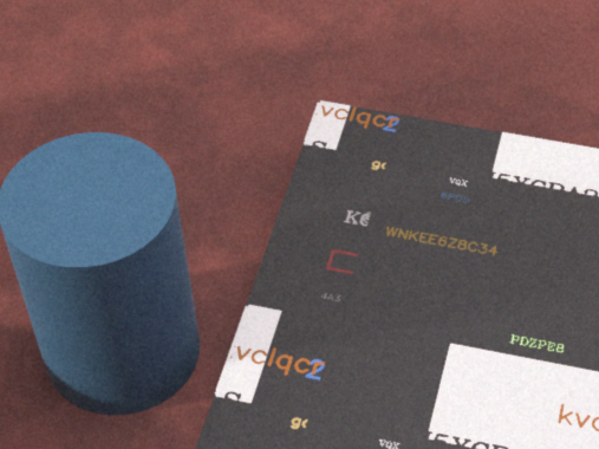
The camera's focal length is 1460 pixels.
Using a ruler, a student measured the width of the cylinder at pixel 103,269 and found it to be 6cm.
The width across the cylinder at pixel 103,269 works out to 6cm.
